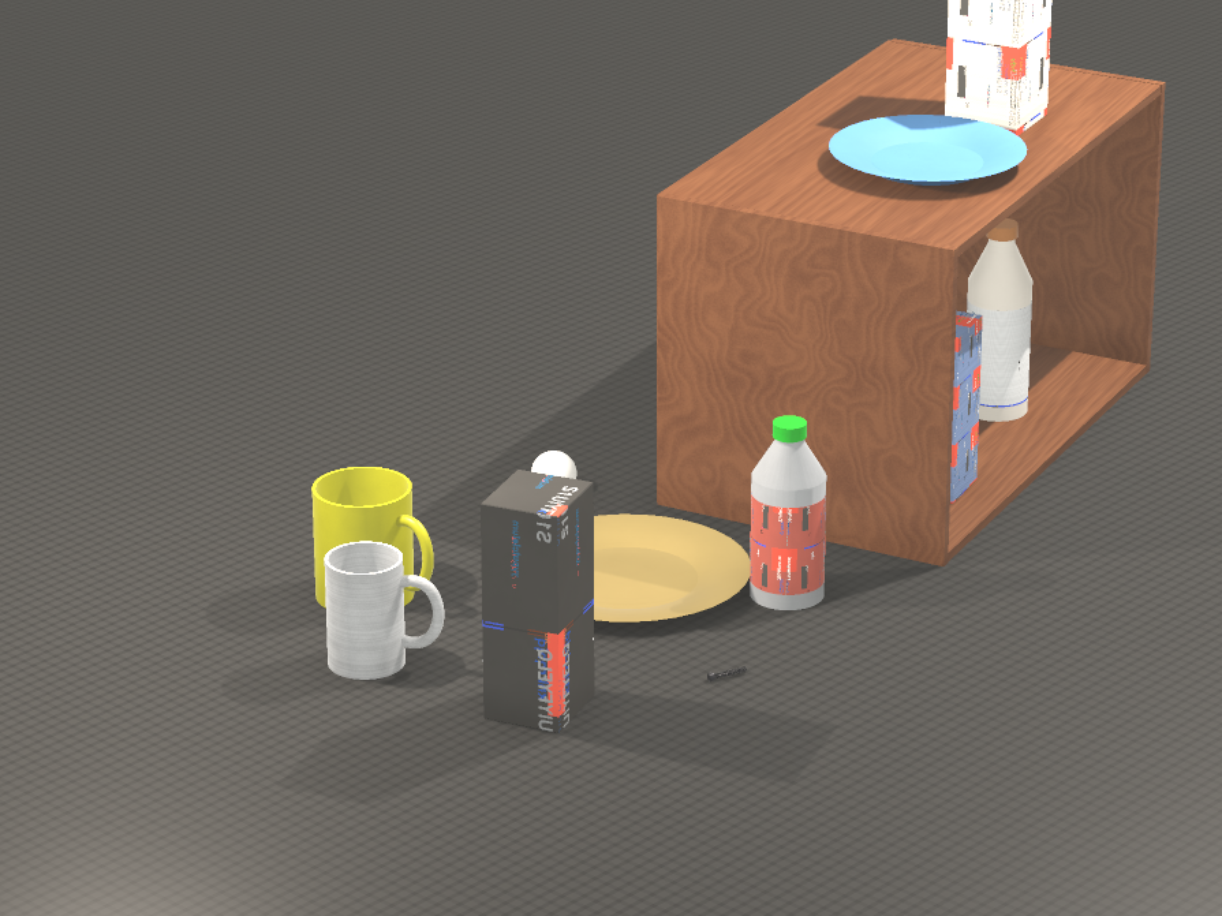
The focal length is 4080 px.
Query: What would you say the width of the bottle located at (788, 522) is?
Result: 0.06 m
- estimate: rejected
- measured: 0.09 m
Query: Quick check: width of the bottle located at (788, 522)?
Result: 0.09 m
